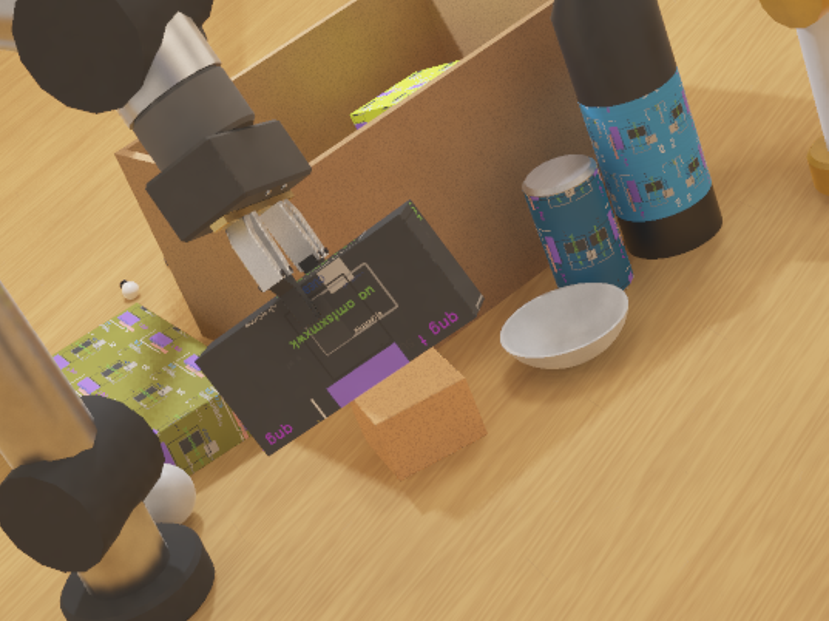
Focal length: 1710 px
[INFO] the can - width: 6.4 cm
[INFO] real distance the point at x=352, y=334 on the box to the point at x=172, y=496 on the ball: 38.9 cm
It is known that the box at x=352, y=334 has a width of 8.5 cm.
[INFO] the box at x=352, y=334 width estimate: 8.5 cm
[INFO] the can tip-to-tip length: 11.1 cm
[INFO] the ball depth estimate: 146 cm
